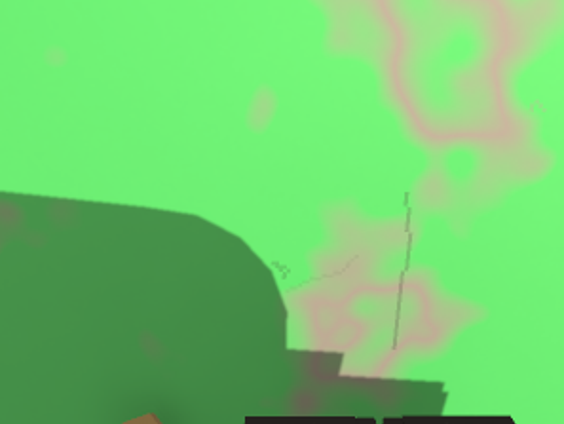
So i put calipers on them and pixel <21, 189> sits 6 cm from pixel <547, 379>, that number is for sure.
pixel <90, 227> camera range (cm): 9
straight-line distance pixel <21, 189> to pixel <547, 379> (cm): 6
